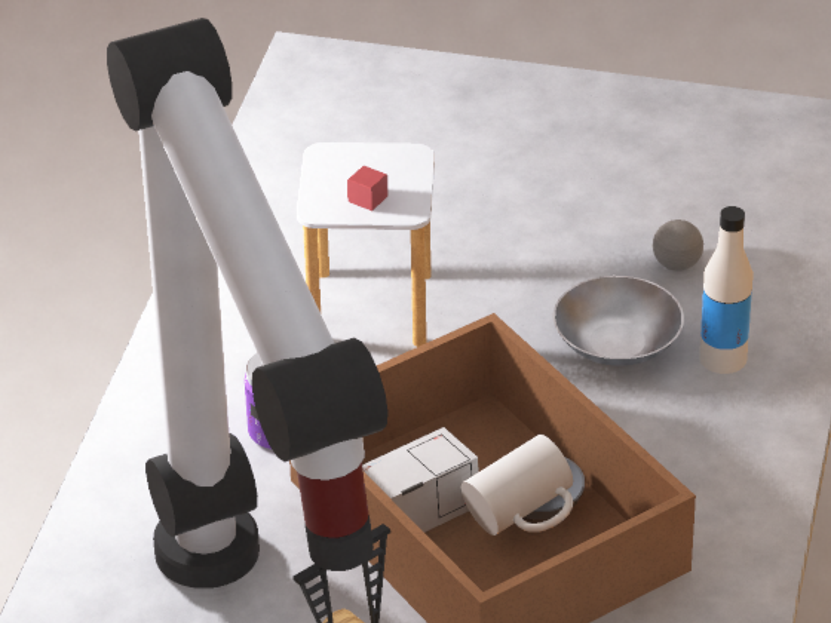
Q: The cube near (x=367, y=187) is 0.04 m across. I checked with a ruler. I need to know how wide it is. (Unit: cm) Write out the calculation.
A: Actual size = 4.0 cm (given)
No estimate is needed, so the answer is 4.0 cm.
